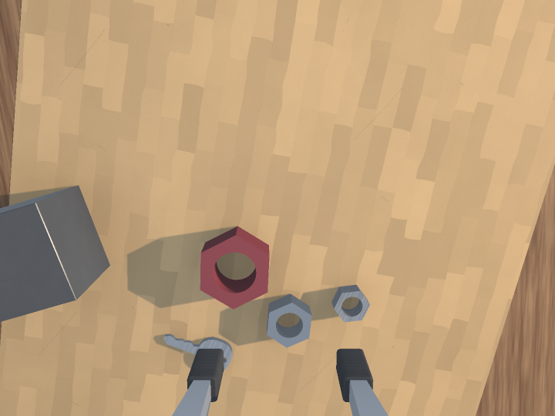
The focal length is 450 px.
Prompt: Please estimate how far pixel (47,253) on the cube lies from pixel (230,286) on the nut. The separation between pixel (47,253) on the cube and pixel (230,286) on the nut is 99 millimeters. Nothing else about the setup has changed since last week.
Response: 99 millimeters

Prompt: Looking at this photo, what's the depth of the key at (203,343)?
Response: roughly 279 millimeters

